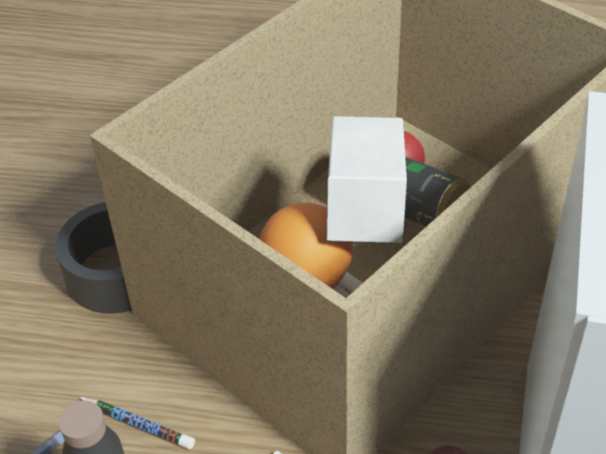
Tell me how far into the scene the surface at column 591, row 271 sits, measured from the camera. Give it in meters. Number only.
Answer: 0.551
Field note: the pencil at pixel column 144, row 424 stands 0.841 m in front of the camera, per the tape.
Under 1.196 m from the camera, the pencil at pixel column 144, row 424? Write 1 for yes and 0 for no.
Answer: 1
